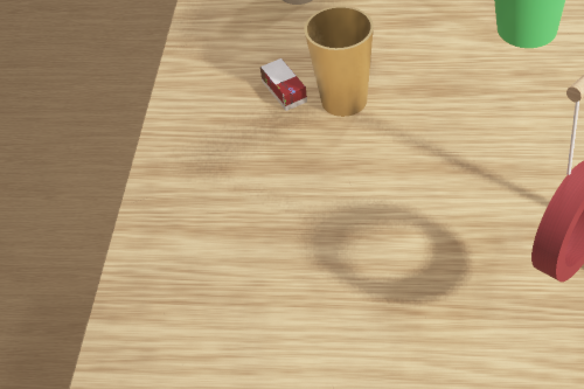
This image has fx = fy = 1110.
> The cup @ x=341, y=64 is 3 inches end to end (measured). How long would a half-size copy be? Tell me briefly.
That comes to 1.5 inches.
